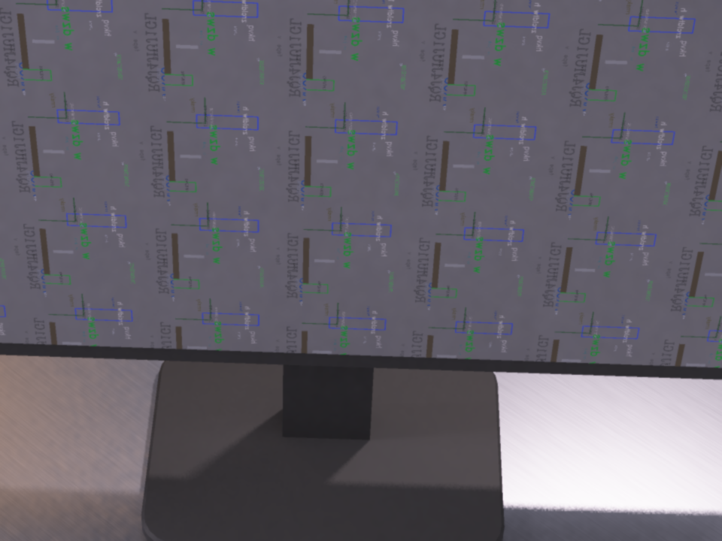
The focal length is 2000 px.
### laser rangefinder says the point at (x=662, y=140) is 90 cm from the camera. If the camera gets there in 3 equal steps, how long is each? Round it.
30 cm

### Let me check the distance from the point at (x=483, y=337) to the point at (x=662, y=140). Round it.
About 15 cm

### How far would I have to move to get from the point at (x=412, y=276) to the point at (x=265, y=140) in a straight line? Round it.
About 11 cm

